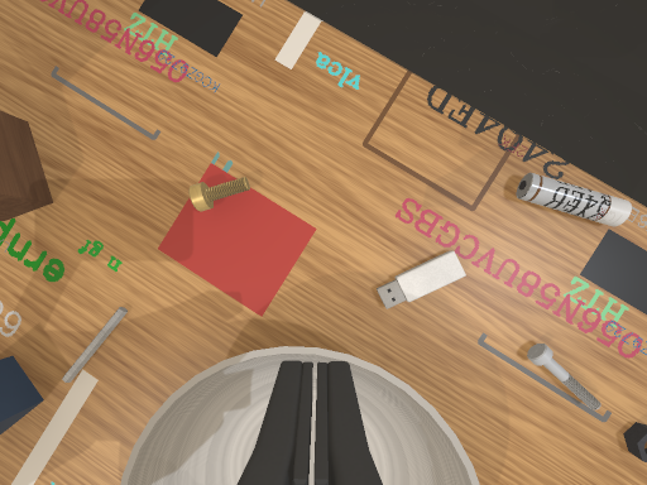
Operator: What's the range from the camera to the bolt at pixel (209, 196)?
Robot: 17.9 cm.
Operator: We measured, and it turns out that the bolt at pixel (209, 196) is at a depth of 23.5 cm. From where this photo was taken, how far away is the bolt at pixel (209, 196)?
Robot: 23.5 cm.
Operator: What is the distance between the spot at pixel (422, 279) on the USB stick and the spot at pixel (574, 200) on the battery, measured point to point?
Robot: 11.1 cm.
